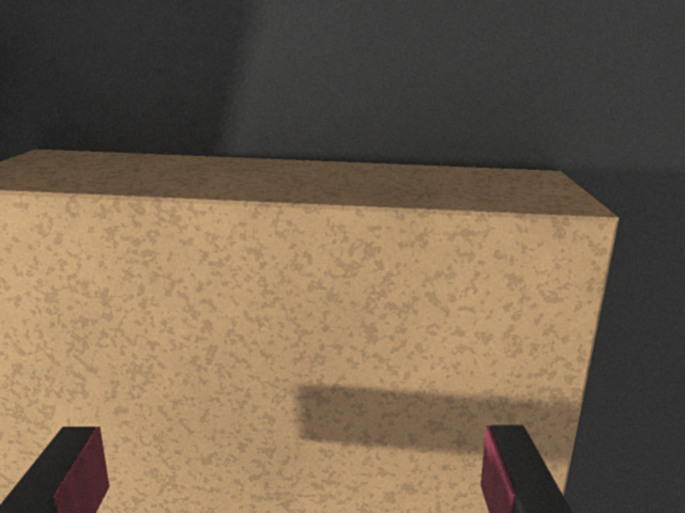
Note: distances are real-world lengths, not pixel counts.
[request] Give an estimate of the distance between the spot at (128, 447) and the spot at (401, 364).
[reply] Approximately 0.07 m.
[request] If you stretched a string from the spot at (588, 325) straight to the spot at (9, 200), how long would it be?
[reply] Somewhere around 0.13 m.
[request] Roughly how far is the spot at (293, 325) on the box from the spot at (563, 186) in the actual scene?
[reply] That's roughly 0.08 m.
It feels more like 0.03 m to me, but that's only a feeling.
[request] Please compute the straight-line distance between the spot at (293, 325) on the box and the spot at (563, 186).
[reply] Just about 0.08 m.
